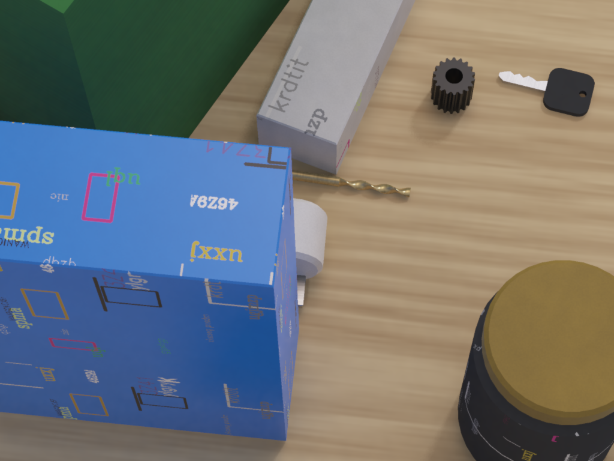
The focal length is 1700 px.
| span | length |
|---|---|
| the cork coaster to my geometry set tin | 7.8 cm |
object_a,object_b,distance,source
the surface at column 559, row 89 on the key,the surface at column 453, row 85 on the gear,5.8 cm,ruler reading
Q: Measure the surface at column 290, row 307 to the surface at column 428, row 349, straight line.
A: 11 cm
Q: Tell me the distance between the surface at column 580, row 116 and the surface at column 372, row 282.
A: 13.8 cm
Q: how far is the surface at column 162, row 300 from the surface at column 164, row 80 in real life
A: 17.5 cm
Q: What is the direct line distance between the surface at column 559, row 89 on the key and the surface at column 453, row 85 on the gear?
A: 5.8 cm
